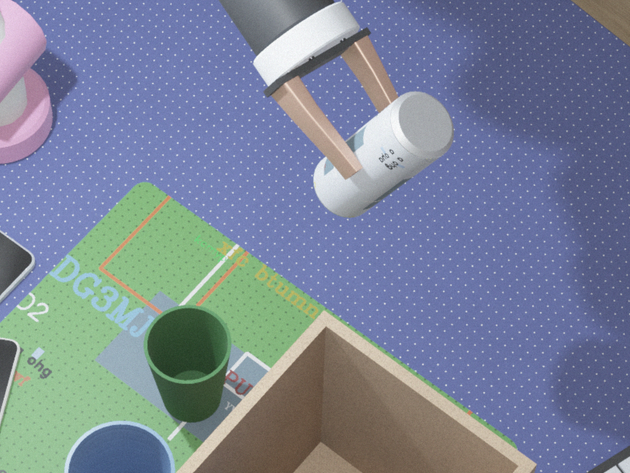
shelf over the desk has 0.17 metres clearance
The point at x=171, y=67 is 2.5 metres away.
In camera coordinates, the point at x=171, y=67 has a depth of 2.5 metres.
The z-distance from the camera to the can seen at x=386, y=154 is 1.9 metres.
